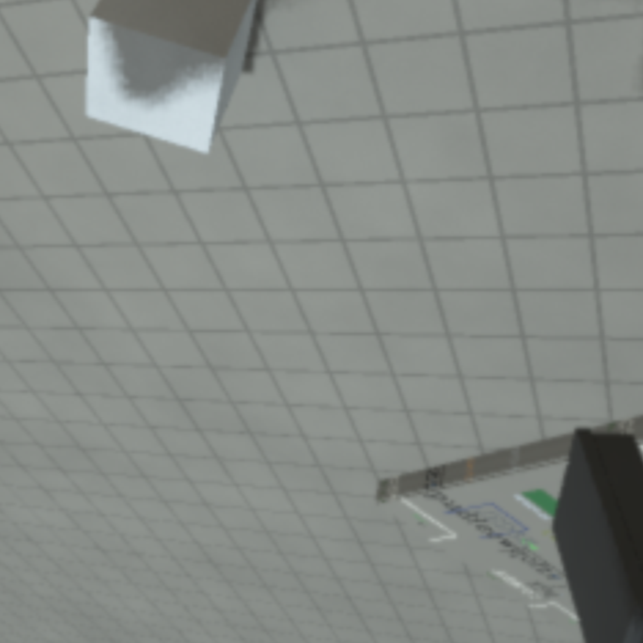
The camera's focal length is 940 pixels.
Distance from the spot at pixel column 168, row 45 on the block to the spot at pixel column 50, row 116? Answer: 8 centimeters
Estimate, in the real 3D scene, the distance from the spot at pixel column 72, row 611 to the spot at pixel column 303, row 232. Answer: 46 centimeters
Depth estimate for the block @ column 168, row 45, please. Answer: 19 centimeters
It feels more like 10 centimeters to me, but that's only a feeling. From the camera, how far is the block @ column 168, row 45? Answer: 19 centimeters
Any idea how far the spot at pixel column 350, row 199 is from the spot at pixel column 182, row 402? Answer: 15 centimeters
